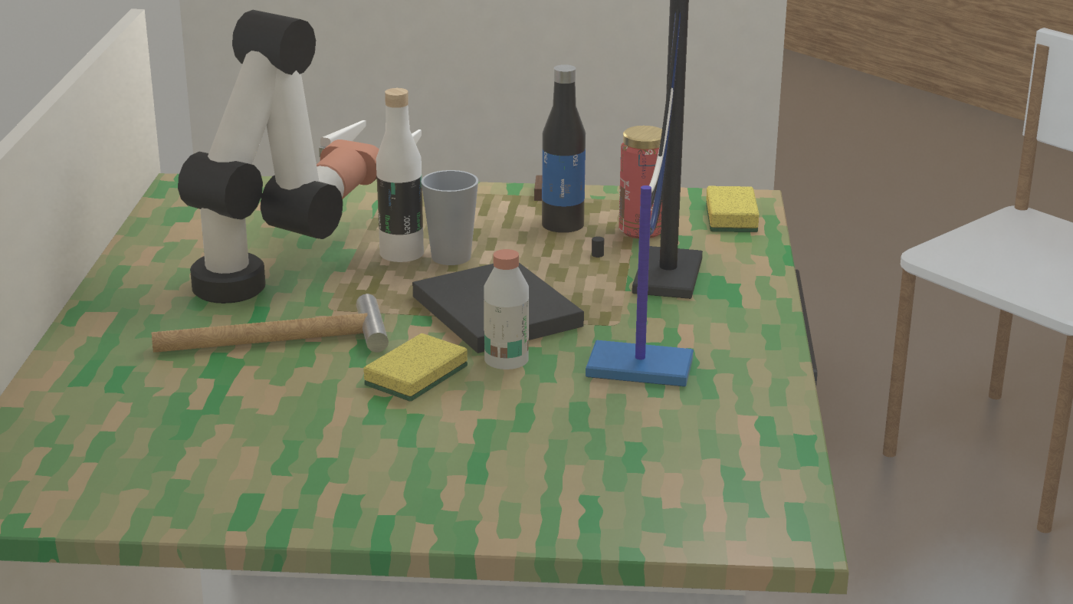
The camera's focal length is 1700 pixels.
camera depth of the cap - 2.3 metres
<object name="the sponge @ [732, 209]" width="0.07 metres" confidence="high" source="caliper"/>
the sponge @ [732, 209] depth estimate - 2.35 metres
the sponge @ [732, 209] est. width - 0.07 metres
